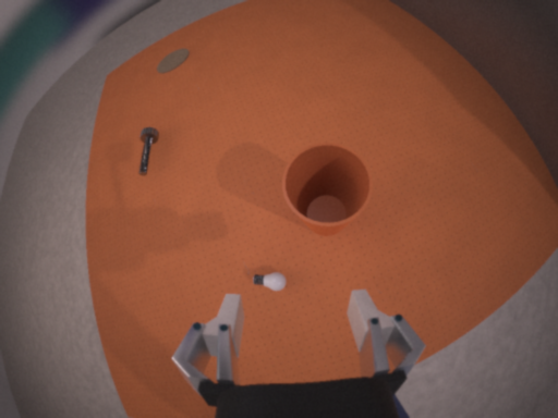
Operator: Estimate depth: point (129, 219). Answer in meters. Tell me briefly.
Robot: Looks like 0.379 m.
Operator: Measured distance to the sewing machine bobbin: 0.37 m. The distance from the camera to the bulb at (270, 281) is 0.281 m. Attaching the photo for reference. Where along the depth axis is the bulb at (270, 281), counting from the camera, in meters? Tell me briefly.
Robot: From what you told me, 0.281 m.
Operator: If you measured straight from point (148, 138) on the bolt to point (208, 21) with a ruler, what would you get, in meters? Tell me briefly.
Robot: Straight line: 0.493 m.
